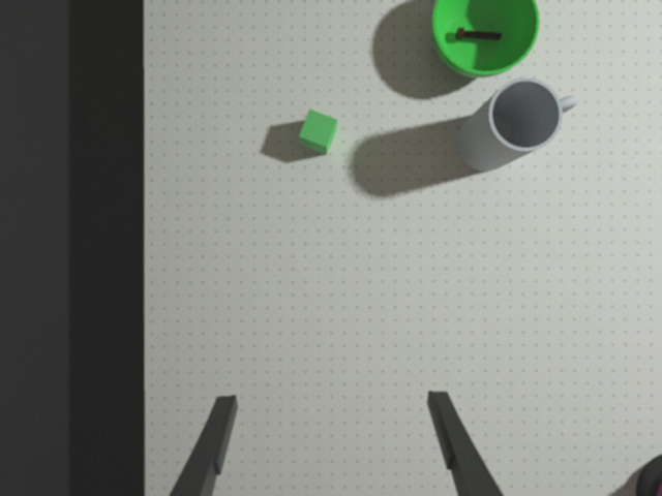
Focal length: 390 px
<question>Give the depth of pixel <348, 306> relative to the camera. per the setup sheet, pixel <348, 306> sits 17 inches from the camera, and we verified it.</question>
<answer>17 inches.</answer>
